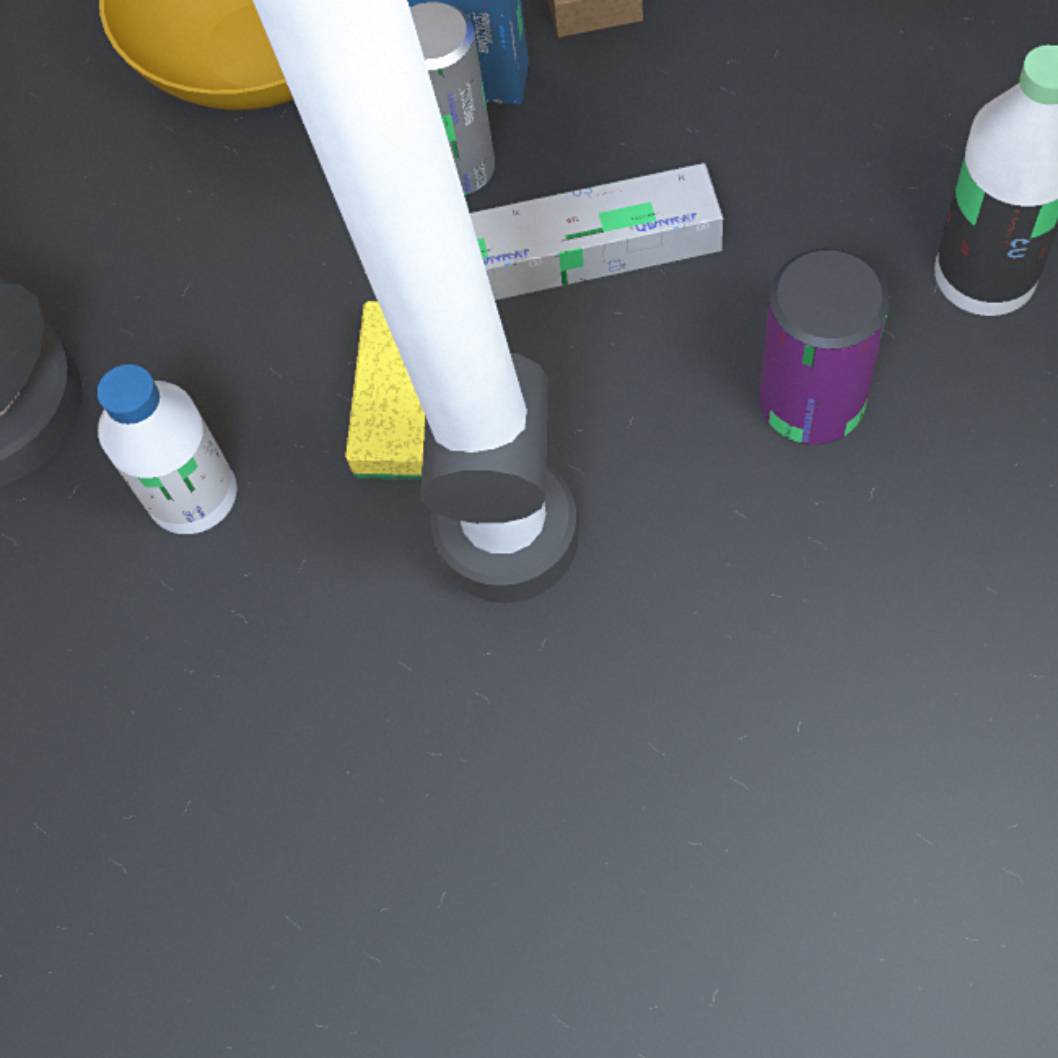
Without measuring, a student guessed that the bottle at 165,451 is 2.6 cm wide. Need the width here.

5.3 cm.

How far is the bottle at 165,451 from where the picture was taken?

86.2 cm.

